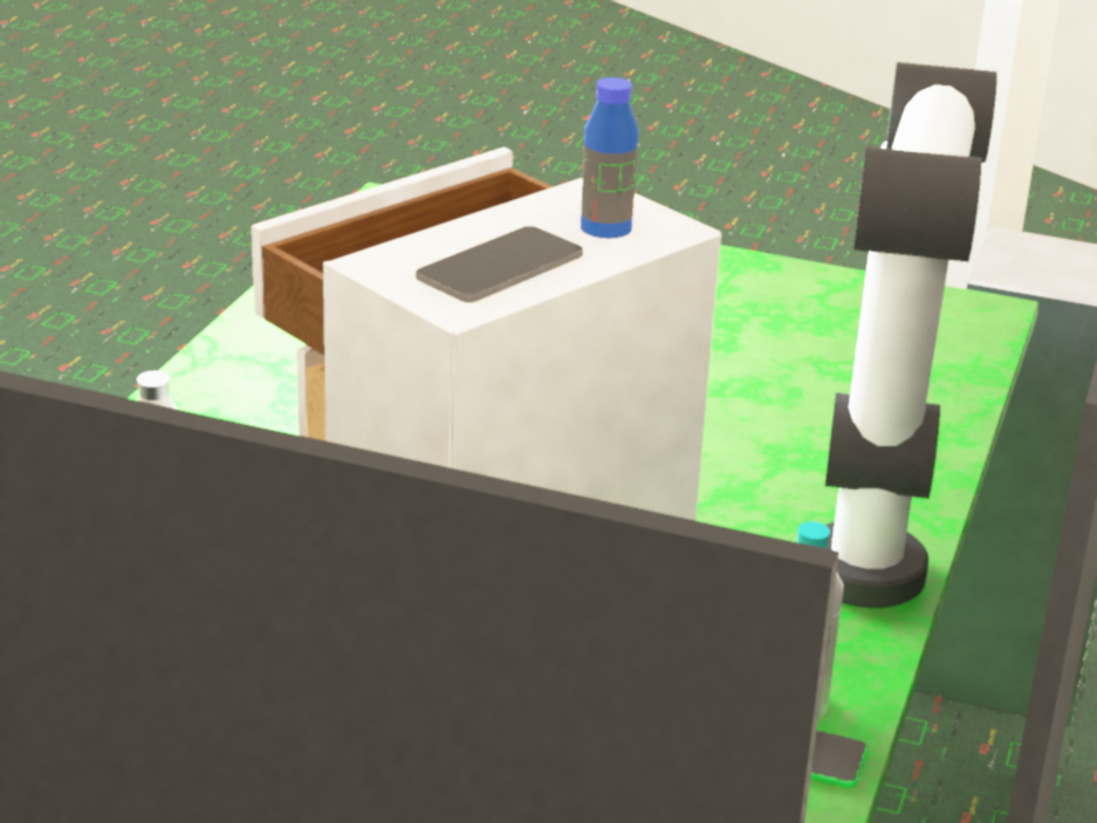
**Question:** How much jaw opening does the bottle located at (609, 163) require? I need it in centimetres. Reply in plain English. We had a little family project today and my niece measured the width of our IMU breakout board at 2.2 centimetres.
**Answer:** My estimate is 5 centimetres.

